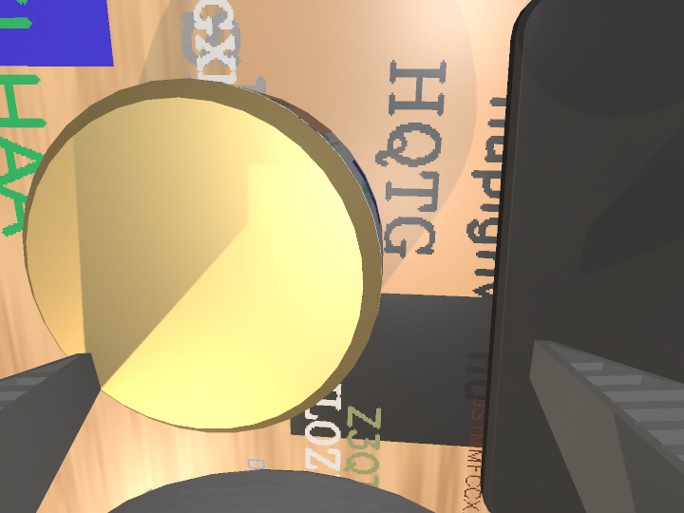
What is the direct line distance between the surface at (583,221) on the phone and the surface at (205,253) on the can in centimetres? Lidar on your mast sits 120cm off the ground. 9.3
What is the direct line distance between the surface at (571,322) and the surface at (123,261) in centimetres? 11.4
